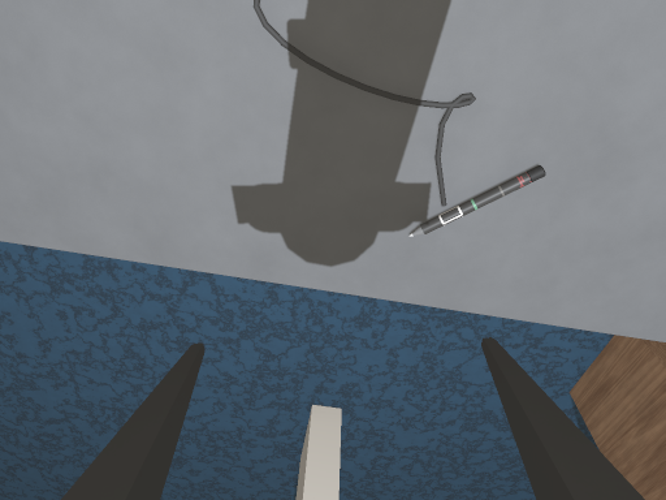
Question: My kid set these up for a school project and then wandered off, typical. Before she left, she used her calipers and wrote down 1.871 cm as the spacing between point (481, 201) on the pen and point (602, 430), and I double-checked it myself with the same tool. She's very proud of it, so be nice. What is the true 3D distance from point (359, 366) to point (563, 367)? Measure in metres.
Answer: Approximately 0.947 m

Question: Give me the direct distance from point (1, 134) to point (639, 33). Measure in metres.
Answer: Approximately 0.524 m

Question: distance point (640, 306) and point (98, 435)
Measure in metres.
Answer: Approximately 2.783 m

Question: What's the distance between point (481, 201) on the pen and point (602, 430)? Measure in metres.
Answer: 1.871 cm can't be right. It looks like about 1.871 m.

